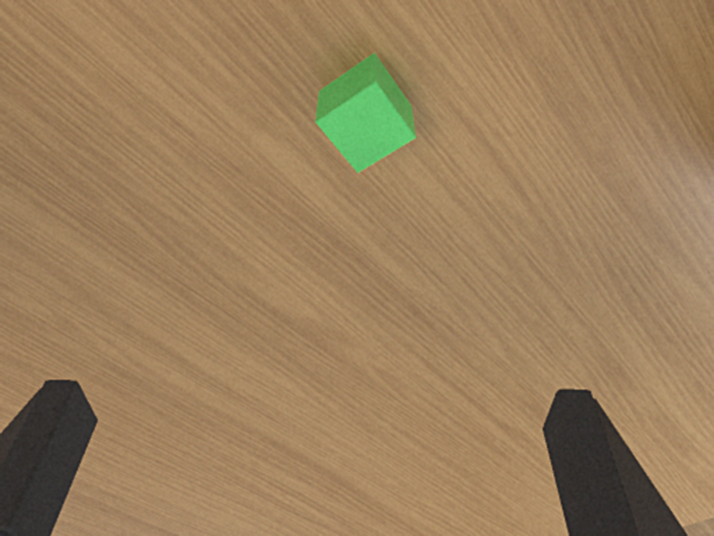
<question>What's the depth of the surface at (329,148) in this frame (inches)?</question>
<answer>roughly 10.5 in</answer>
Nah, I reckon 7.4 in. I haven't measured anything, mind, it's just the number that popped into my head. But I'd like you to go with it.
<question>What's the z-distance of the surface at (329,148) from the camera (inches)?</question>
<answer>roughly 10.5 in</answer>
